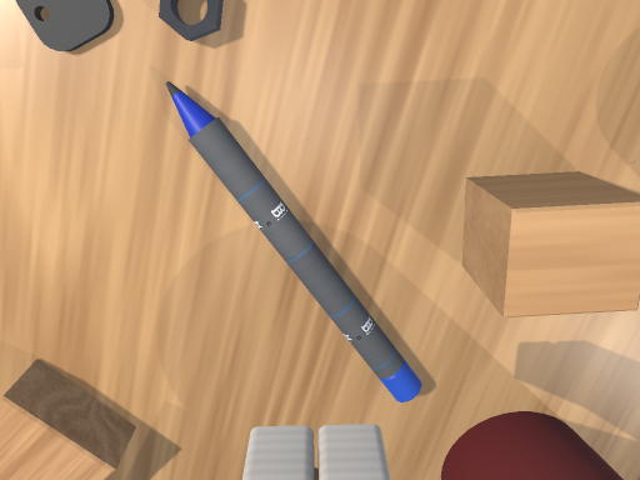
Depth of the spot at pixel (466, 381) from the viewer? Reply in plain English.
The camera sees the spot at pixel (466, 381) at a depth of 7.6 inches.
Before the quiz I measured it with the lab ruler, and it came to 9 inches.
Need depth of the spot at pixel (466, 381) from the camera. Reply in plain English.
In camera coordinates, the spot at pixel (466, 381) has a depth of 9 inches.
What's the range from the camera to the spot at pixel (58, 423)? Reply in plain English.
The spot at pixel (58, 423) sits 7.9 inches from the camera.
